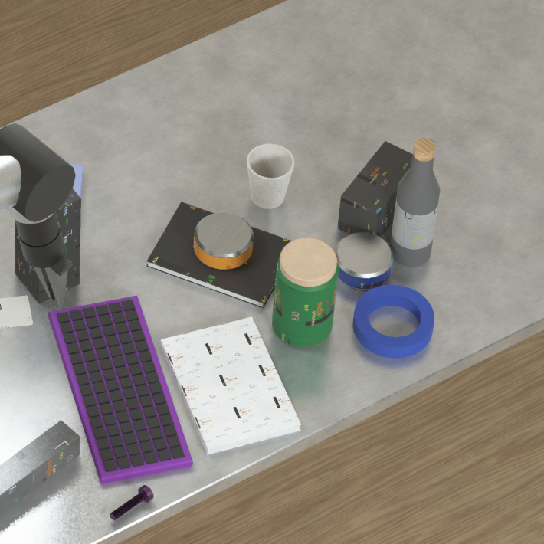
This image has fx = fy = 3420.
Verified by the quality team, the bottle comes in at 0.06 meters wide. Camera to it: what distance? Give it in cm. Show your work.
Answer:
Physical span ≈ 6.0 cm (from the question)
Opposite edges: (396, 199), (437, 204)
Span in pixels = √((437 − 396)² + (204 − 199)²) = 41 px
Distance = focal length × physical span ÷ span in pixels = 3420 × 6.0 ÷ 41 = 500.5 cm
